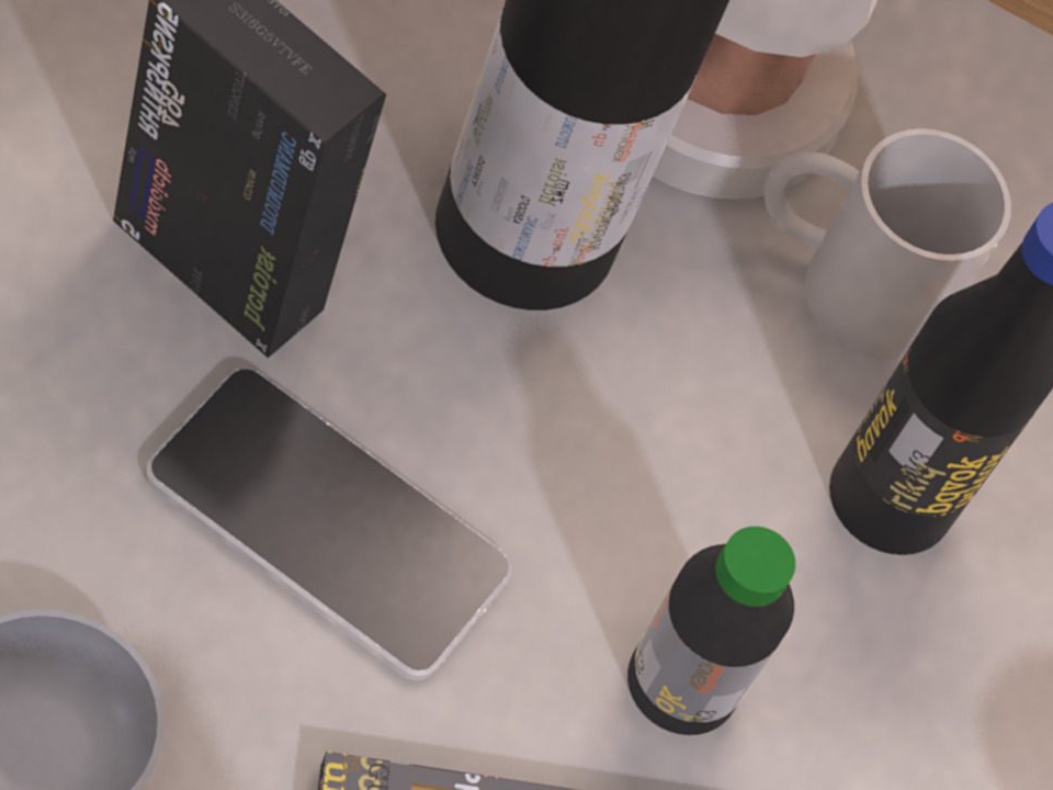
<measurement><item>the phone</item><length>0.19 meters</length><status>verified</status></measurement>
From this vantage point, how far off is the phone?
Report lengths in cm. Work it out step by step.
Physical size: about 19.0 cm (given)
Edges: (189, 416), (471, 627)
Size in the image = sqrt((471 - 189)^2 + (627 - 416)^2) = 352 px
Focal length: about 3000 px
Depth = focal length * physical size / size in the image = 3000 * 19.0 / 352 = 161.9 cm
